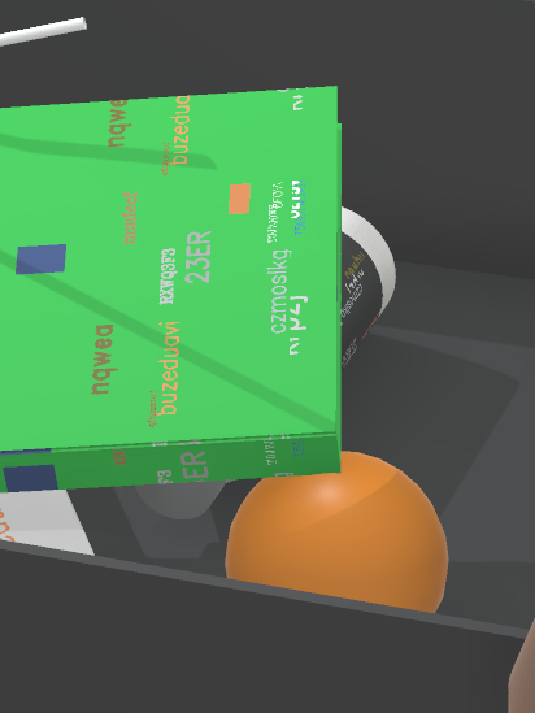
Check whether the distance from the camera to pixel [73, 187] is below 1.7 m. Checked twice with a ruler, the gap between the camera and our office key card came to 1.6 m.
yes

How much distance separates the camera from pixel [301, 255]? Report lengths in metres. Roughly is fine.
Maybe 1.3 m.

